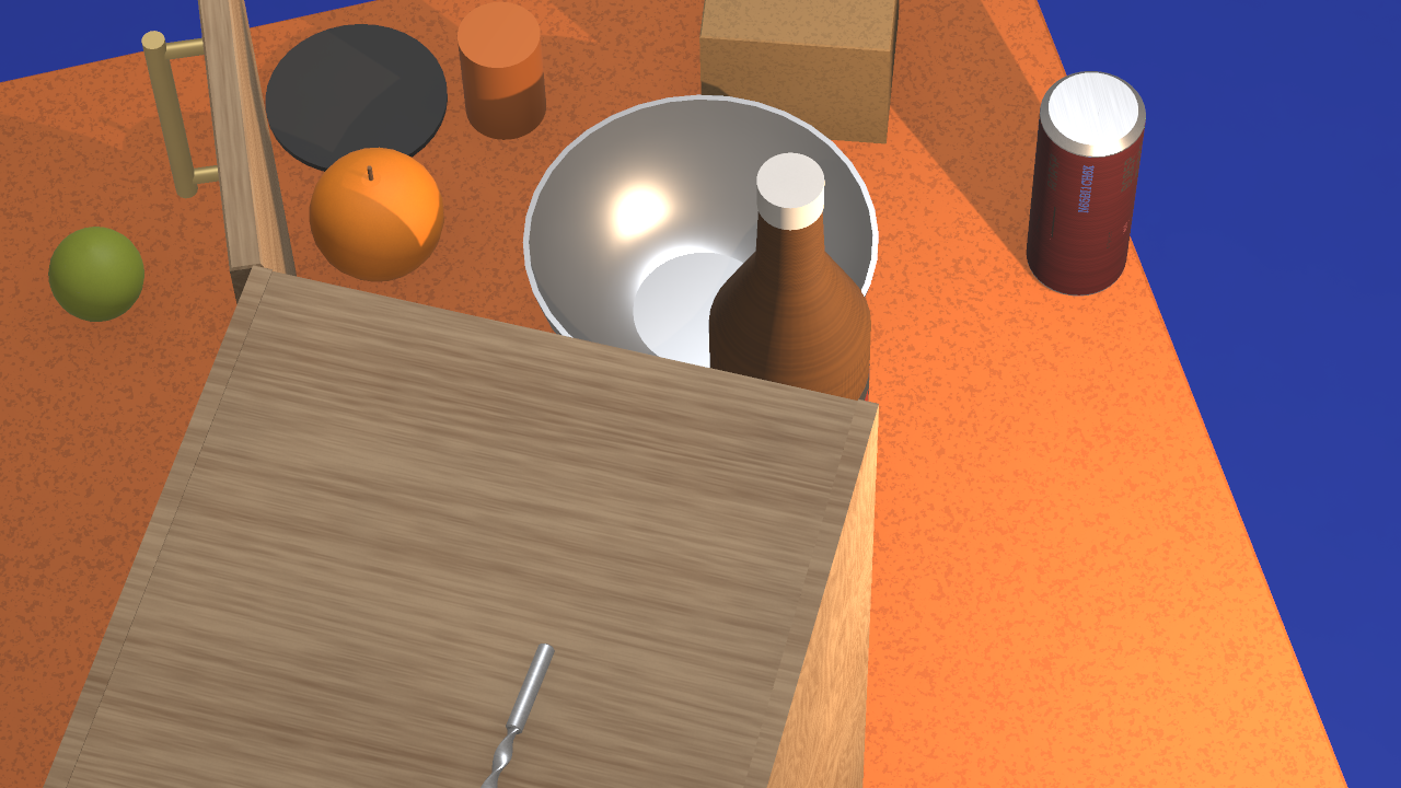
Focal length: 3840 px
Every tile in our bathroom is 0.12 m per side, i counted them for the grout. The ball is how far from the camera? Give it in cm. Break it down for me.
Actual span ≈ 4.9 cm
Edges: (48, 274), (143, 274)
Span in the image = 143 − 48 = 95 px
Distance = focal length × actual span ÷ span in the image = 3840 × 4.9 ÷ 95 = 198.1 cm
